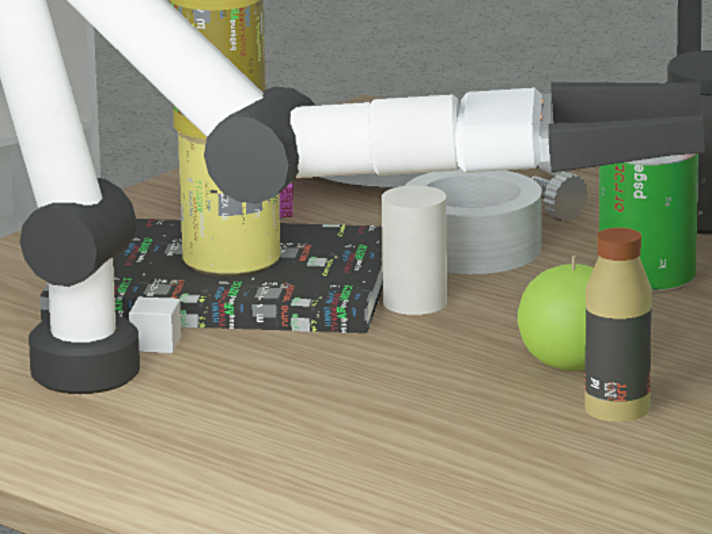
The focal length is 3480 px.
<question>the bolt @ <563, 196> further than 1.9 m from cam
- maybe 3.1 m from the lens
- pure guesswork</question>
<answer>Yes</answer>
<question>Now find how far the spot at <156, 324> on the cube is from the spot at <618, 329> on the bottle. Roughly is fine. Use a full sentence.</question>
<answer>The vector from the spot at <618, 329> on the bottle to the spot at <156, 324> on the cube has a length of 0.4 m.</answer>
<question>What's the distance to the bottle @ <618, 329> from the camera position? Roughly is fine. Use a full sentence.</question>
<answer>Relative to the camera, the bottle @ <618, 329> sits at a depth of 2.4 m.</answer>
